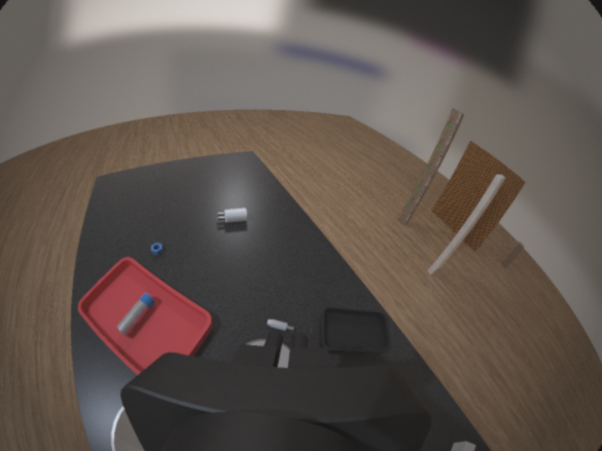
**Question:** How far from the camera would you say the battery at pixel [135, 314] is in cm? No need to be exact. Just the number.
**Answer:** 24

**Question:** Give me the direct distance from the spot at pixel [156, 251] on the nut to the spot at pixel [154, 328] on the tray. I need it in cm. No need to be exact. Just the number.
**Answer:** 14

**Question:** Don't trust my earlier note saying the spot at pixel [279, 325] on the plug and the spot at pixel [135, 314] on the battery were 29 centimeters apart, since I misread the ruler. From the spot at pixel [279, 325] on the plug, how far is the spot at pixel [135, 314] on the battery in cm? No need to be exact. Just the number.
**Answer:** 20

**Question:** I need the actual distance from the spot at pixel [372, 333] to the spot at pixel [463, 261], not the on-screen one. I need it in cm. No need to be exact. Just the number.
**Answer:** 229

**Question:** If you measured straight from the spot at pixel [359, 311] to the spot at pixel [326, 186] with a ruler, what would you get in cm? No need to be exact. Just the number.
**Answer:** 215

